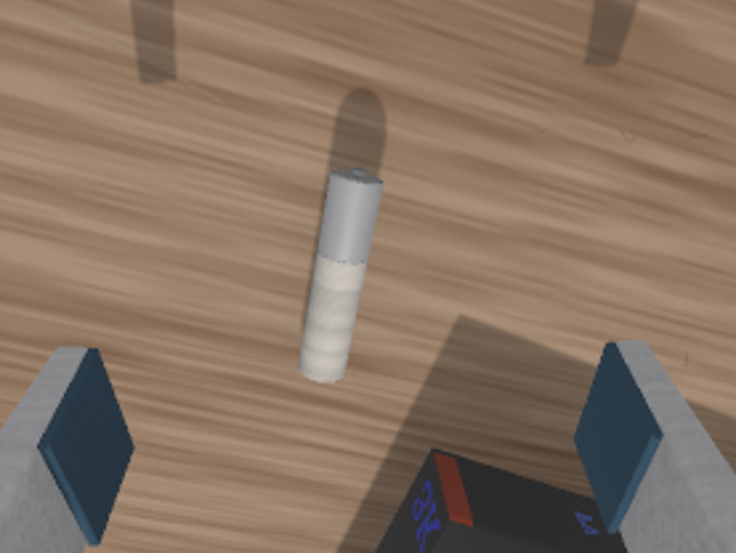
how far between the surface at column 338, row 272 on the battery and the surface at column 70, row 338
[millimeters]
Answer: 63 mm
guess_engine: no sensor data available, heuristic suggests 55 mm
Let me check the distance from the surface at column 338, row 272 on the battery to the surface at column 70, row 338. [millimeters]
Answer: 63 mm
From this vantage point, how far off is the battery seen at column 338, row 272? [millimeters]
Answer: 117 mm
